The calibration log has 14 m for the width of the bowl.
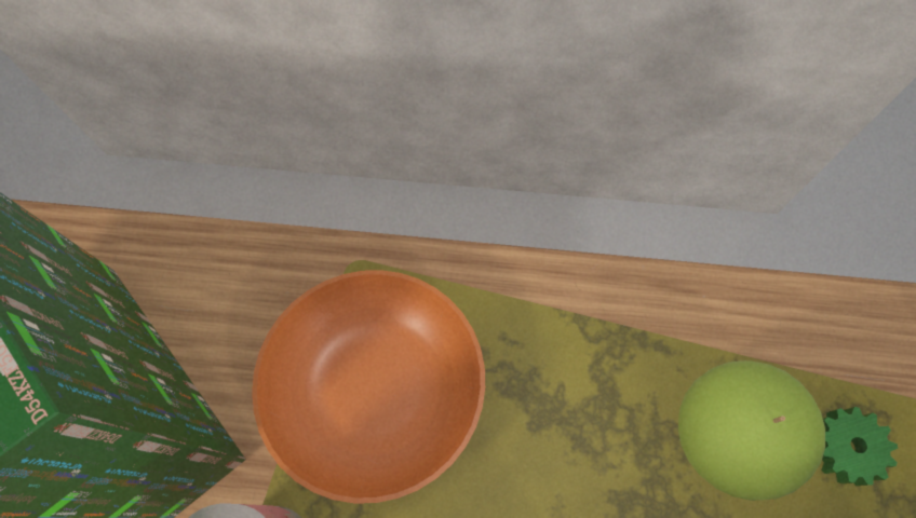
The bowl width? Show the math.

14 m can't be right, so I'll go by the picture.
Depth: about 42.3 cm
Opposite edges: (253, 386), (484, 386)
Apparent span = 484 - 253 = 231 px
Focal length: about 680 px
Physical span = depth * apparent span / focal length = 42.3 * 231 / 680 = 14.4 cm
